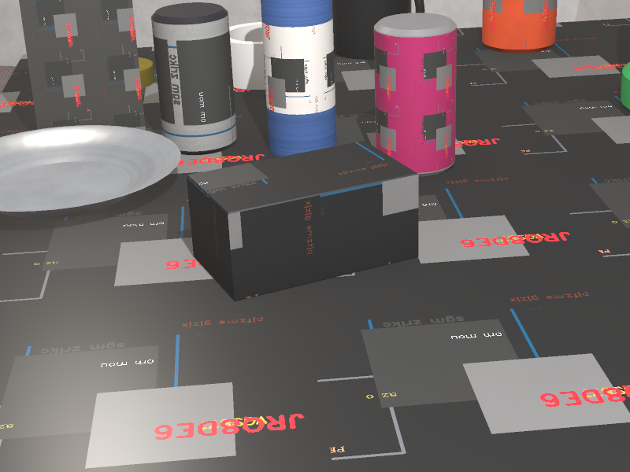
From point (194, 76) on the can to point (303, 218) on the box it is 277 millimeters.
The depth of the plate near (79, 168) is 965 millimeters.
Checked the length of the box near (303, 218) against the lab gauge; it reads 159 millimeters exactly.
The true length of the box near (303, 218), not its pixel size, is 159 millimeters.
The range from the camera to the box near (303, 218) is 737 millimeters.
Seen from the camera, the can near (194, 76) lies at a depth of 966 millimeters.
